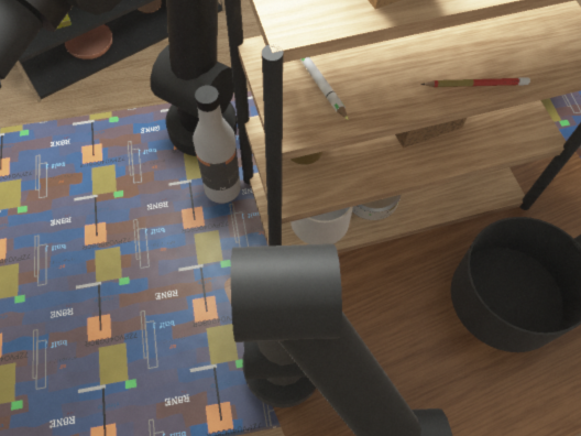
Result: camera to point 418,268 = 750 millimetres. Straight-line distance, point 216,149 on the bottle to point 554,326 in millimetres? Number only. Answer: 472
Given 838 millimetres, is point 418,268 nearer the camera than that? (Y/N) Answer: Y
